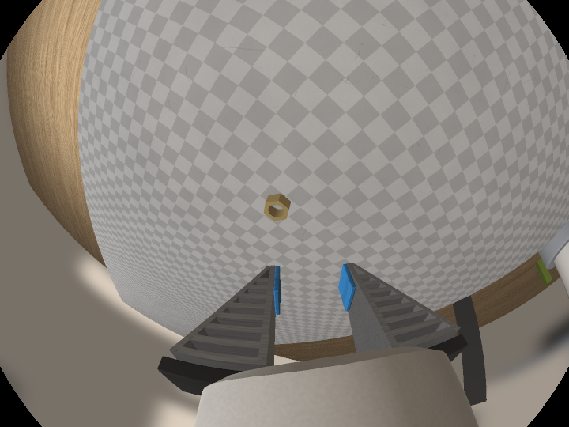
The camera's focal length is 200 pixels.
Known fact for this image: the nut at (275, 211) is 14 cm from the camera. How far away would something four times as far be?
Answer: 56 cm.
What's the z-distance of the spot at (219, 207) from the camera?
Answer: 15.2 cm.
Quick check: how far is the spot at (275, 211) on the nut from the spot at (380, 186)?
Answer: 7.2 cm.
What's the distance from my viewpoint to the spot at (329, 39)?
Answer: 6.7 cm.
